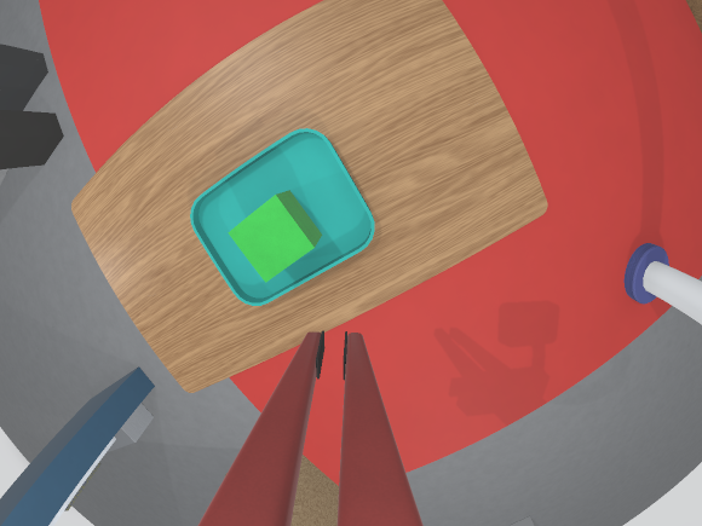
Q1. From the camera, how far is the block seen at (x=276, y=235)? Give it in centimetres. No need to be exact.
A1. 30 centimeters.

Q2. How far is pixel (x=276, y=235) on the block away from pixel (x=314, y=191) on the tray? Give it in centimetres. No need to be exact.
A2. 7 centimeters.

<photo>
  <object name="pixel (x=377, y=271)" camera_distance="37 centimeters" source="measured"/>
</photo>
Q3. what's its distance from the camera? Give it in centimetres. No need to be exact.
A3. 37 centimeters.

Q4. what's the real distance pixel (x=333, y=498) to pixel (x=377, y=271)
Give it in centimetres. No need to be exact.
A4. 148 centimeters.

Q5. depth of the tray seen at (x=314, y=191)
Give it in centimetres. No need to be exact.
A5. 34 centimeters.

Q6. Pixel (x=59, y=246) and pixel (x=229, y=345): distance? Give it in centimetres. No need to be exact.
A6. 153 centimeters.

